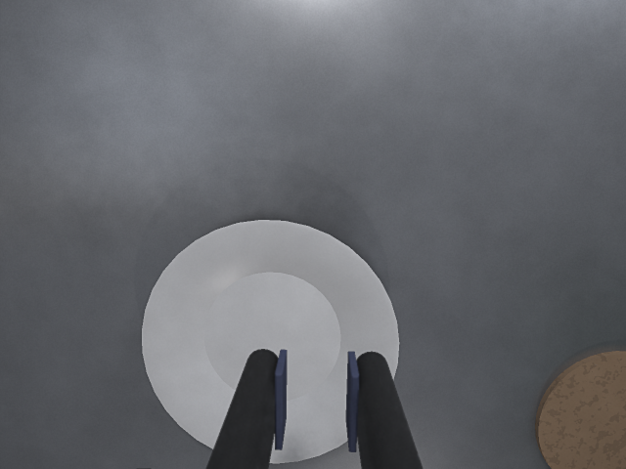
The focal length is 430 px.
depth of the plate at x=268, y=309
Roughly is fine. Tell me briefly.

I'd estimate 25 cm.

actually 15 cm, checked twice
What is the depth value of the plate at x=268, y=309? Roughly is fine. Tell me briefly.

15 cm, going by the figure you gave.

